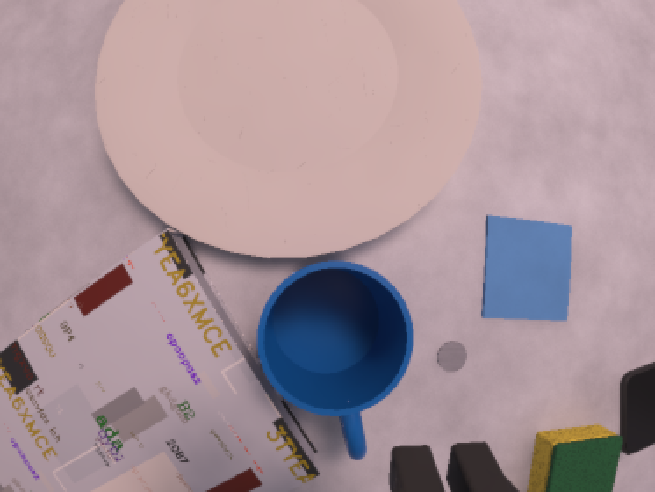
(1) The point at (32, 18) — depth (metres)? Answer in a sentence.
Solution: Measured from the camera, the point at (32, 18) is 0.271 m away.
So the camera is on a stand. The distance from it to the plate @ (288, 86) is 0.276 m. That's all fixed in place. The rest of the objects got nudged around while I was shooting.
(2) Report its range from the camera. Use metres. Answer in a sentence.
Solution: Along the camera's viewing axis, the plate @ (288, 86) is 0.276 m out.
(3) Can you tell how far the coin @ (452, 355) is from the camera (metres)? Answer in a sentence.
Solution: The depth of the coin @ (452, 355) is 0.276 m.
